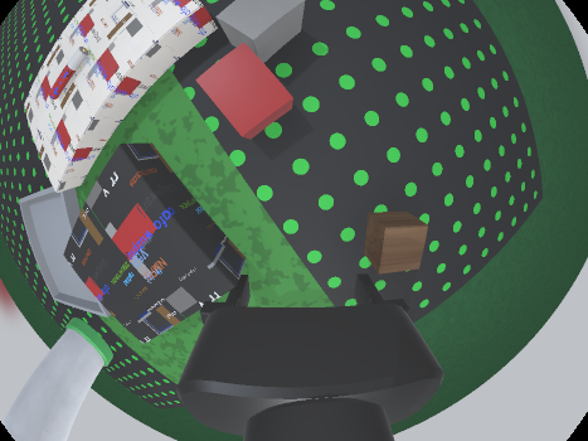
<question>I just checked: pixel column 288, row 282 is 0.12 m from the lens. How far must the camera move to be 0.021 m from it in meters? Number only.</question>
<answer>0.099</answer>
